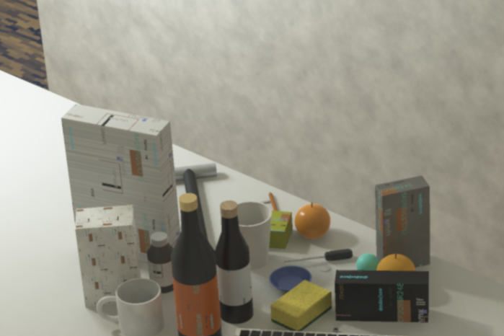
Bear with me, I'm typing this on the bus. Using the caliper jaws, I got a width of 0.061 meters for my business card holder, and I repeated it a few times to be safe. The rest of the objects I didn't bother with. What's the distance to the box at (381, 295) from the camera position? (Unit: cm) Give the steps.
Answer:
Physical size ~ 9.0 cm
Edges: (381, 321), (382, 270)
Size in the image = sqrt((382 - 381)**2 + (321 - 270)**2) = 51 px
Focal length ~ 1910 px
Distance from the camera = focal length * physical size / size in the image = 1910 * 9.0 / 51 = 337.1 cm
